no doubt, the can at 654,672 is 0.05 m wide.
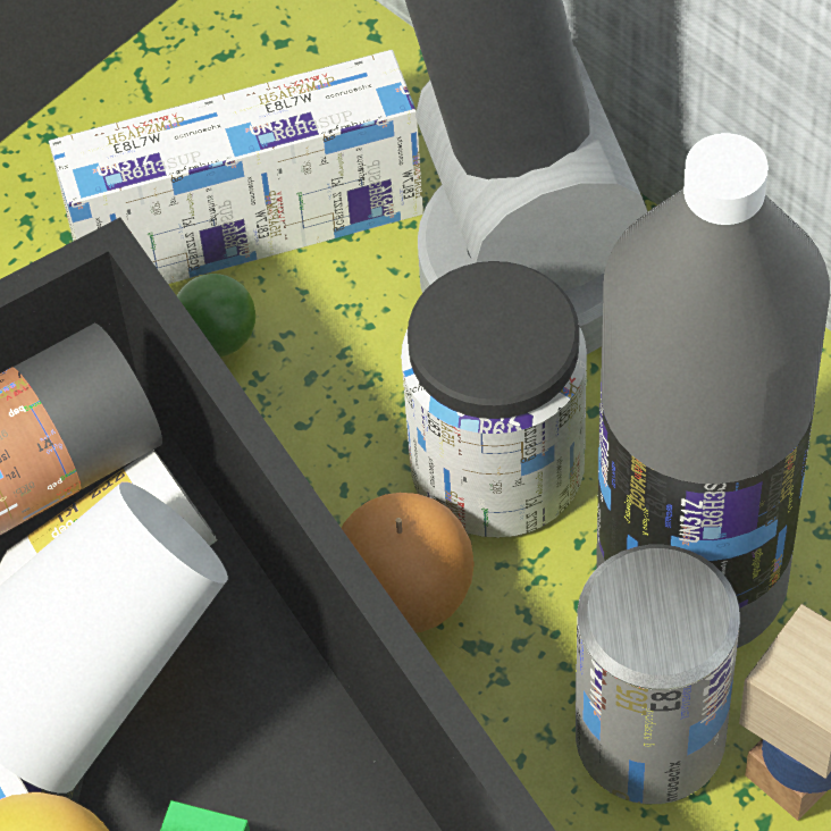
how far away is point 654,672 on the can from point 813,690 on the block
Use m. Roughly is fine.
About 0.06 m
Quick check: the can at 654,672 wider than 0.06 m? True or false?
False
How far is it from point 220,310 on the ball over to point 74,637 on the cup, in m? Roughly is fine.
About 0.19 m
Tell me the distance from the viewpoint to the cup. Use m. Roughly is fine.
About 0.91 m
